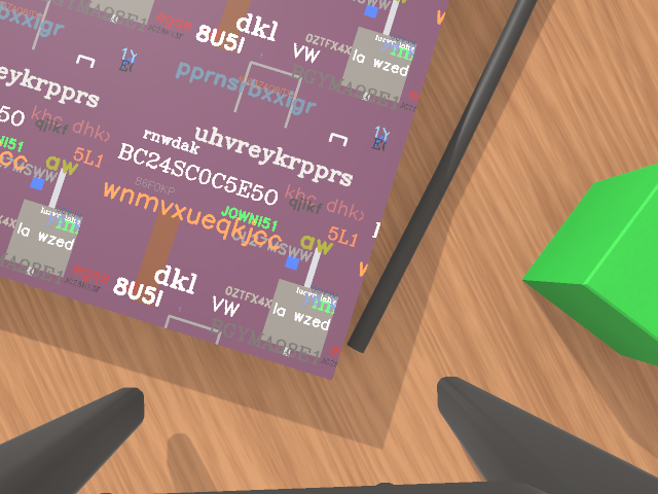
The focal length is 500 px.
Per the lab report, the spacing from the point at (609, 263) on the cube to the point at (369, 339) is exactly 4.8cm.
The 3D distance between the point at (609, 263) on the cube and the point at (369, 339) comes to 4.8cm.
